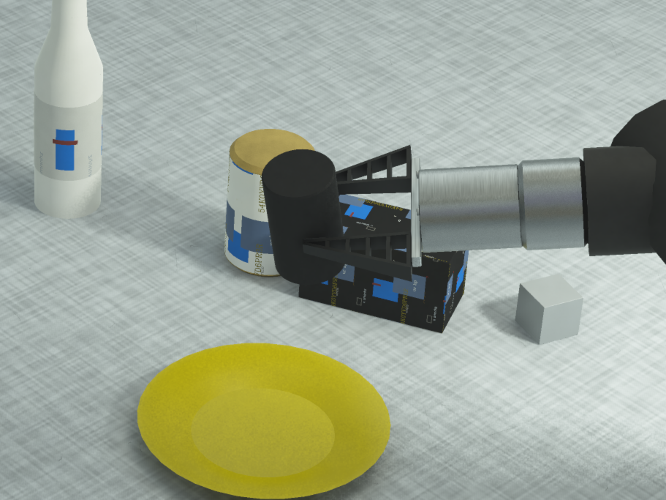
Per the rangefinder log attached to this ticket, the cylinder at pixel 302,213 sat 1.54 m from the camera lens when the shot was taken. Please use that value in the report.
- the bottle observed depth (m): 2.15
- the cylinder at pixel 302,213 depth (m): 1.54
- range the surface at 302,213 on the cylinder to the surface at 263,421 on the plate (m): 0.46
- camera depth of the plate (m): 1.97
